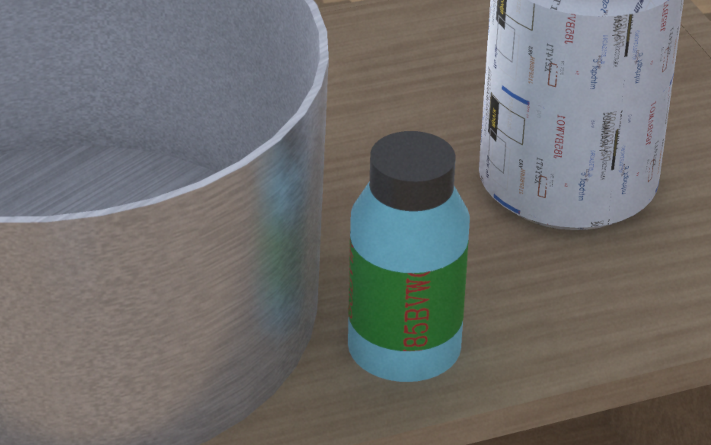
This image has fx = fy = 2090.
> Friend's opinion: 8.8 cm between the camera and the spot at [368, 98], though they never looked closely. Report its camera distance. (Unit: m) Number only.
0.912
